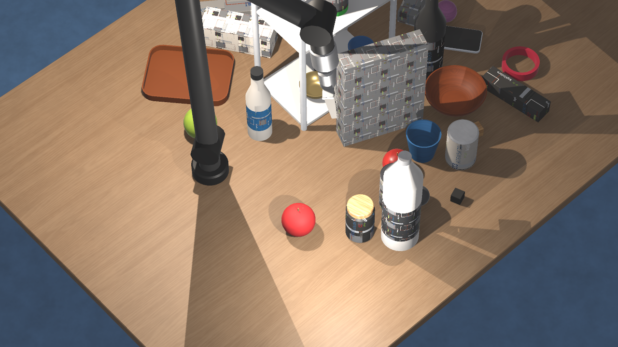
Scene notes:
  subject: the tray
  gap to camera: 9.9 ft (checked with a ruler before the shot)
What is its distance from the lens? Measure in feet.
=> 9.9
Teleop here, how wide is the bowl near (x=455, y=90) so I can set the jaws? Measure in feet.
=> 0.4
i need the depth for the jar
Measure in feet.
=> 9
